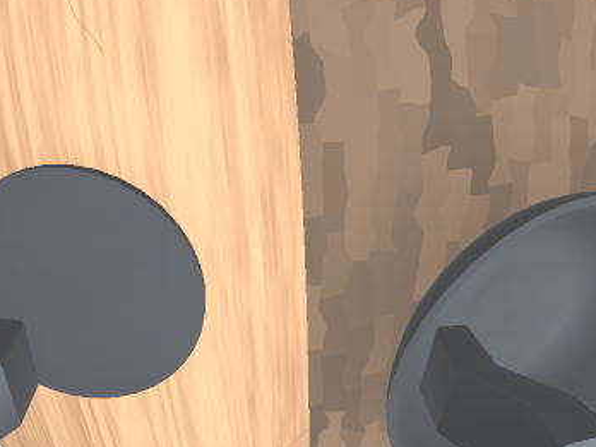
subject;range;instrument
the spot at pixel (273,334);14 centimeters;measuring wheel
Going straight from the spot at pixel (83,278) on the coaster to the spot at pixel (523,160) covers 12 centimeters.
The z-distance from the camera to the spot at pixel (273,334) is 14 centimeters.
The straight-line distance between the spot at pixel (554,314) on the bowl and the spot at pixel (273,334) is 8.7 centimeters.
